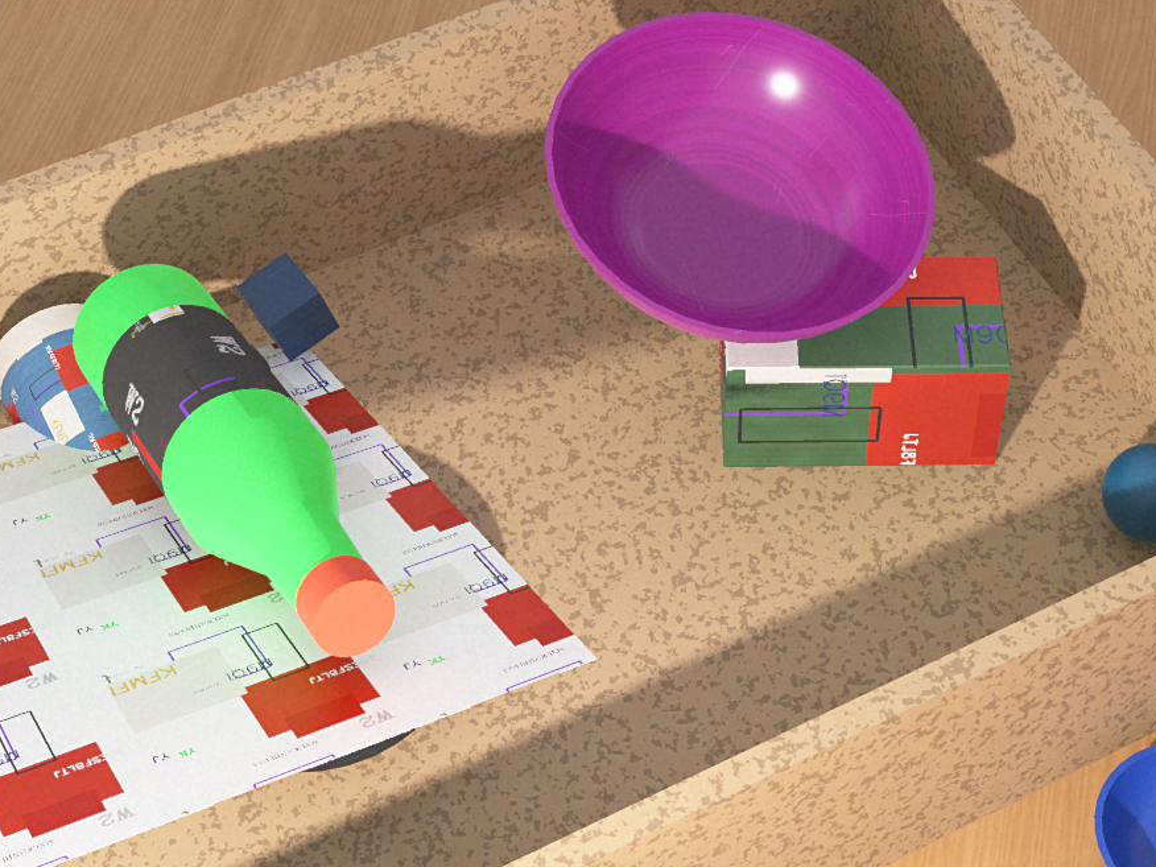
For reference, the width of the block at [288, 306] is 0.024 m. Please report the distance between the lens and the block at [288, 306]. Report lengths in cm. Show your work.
Actual size ≈ 2.4 cm (as stated)
Edges: (261, 325), (314, 288)
Apparent size = sqrt((314 - 261)^2 + (325 - 288)^2) = 65 px
Focal length ≈ 2600 px
Distance from the camera = focal length * actual size / apparent size = 2600 * 2.4 / 65 = 96.0 cm
